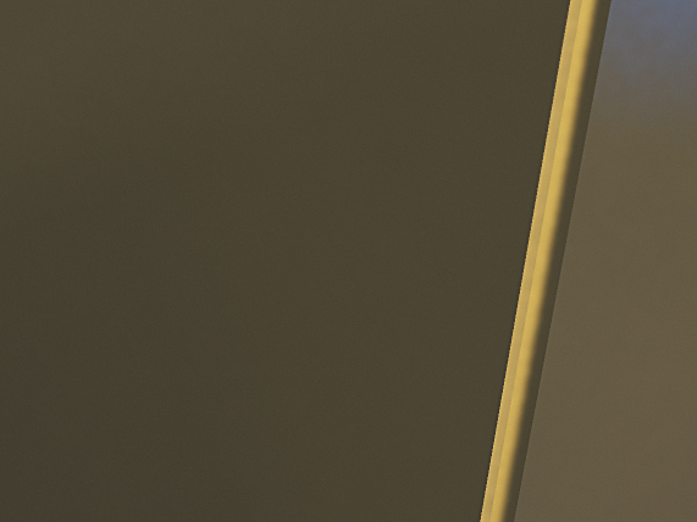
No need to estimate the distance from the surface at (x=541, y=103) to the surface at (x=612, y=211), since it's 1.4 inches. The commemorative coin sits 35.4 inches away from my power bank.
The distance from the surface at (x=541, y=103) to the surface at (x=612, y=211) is 1.4 inches.
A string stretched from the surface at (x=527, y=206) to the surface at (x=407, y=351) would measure 2 inches.
